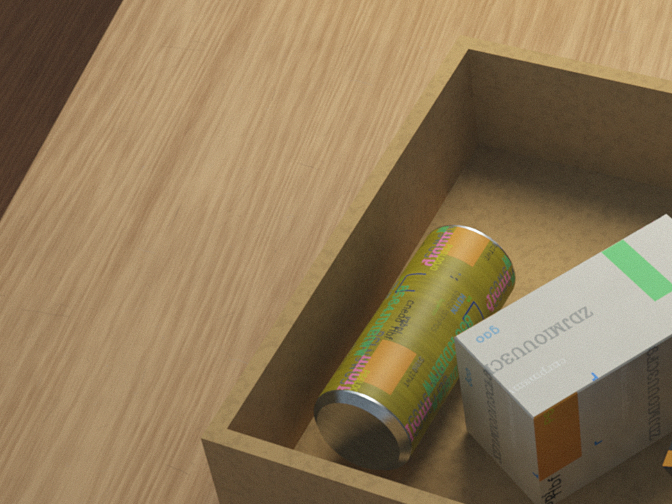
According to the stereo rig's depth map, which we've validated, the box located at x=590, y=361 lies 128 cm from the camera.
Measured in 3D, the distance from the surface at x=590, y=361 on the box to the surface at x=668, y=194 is 27 cm.
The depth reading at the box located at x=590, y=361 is 128 cm.
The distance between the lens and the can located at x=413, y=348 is 134 cm.
